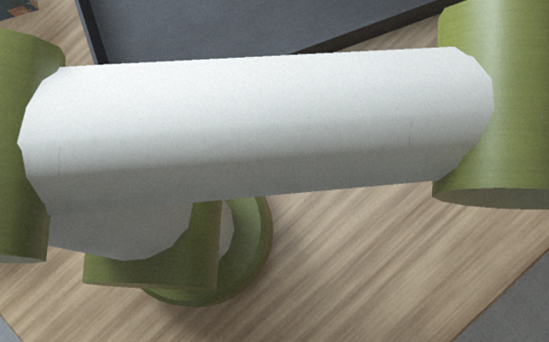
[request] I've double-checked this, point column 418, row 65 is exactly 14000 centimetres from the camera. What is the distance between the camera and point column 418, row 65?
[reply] It looks closer to 55.5 centimetres, so I'd double-check that 14000 centimetres.
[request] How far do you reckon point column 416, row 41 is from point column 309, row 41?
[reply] 8.7 centimetres
